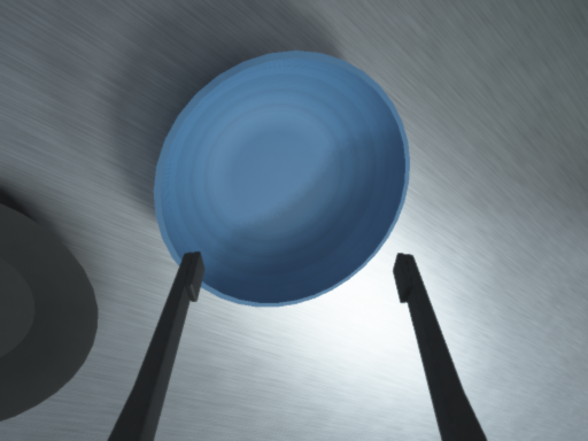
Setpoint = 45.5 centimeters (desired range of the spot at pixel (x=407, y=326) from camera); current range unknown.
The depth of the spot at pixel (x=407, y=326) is 32.8 centimeters.
